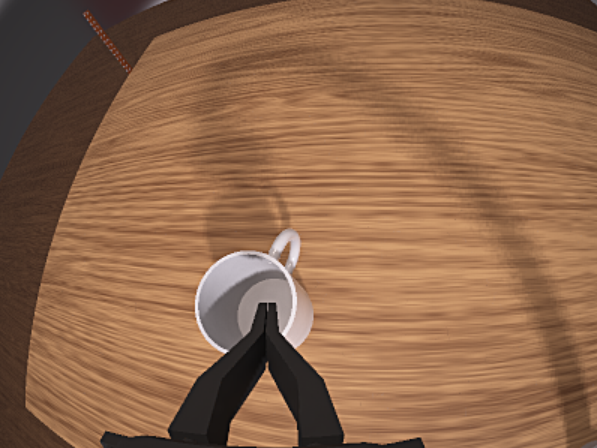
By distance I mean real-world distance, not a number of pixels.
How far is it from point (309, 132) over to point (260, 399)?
0.327 m

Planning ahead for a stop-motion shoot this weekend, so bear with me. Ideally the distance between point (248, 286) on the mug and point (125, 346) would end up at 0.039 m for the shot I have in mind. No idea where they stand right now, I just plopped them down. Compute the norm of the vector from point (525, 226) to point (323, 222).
0.244 m

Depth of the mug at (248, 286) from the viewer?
0.296 m

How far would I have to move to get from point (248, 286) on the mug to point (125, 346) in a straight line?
0.191 m

